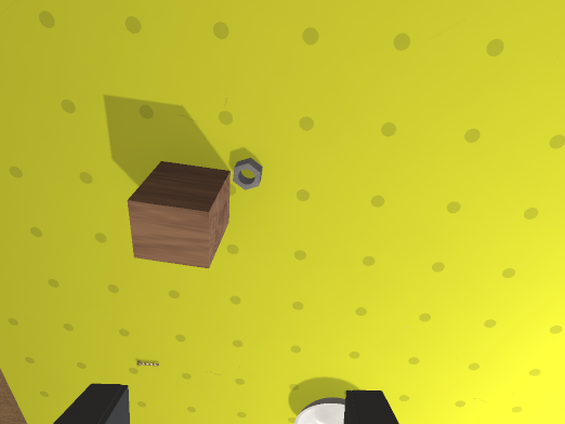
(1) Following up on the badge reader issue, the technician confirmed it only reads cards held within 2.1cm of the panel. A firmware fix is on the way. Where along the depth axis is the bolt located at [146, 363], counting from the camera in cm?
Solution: The bolt located at [146, 363] sits about 45.9cm away.
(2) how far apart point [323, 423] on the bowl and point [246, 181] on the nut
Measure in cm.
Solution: Approximately 29.7cm.
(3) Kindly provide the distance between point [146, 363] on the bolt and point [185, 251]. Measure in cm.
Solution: About 21.5cm apart.
